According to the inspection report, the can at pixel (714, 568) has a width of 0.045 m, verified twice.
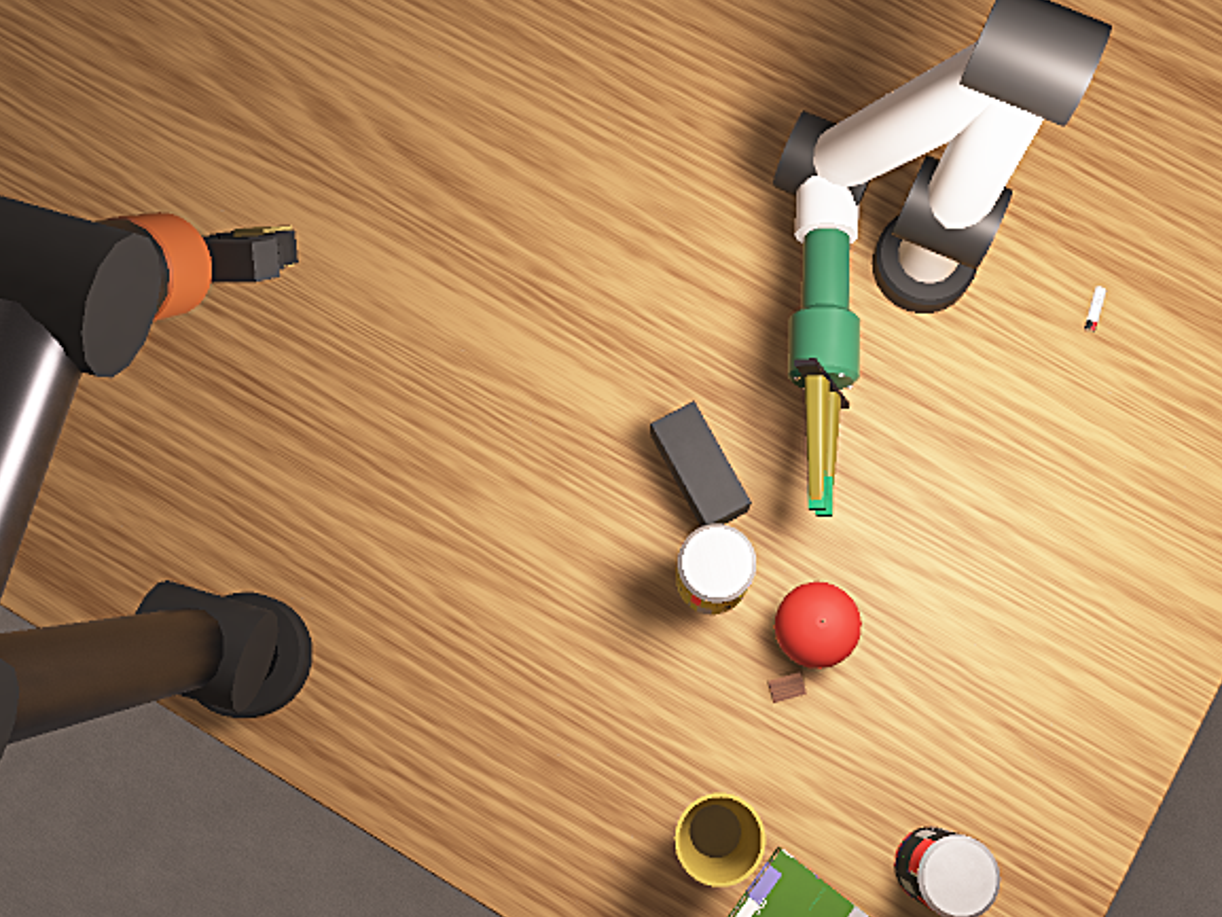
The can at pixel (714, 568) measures 0.045 m across.
